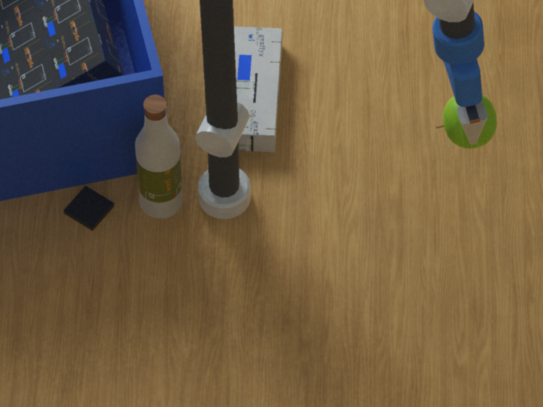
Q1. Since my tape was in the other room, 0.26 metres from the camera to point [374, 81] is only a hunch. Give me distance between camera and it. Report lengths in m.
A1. 3.92 metres

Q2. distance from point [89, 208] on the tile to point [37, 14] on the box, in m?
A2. 0.29 metres

